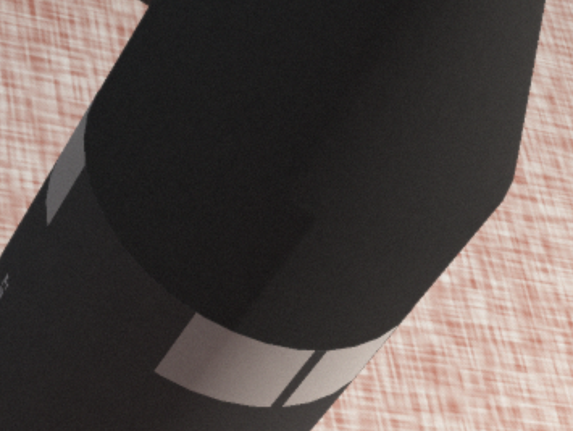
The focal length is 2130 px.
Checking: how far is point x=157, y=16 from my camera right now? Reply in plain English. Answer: 38.9cm from the camera.
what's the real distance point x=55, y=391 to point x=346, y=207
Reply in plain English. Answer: Looks like 8.6cm.
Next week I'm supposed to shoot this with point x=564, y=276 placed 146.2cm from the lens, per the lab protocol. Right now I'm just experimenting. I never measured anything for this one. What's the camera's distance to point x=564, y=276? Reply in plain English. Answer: It's 69cm away.
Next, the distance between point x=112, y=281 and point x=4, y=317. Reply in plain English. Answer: 4.2cm or so.
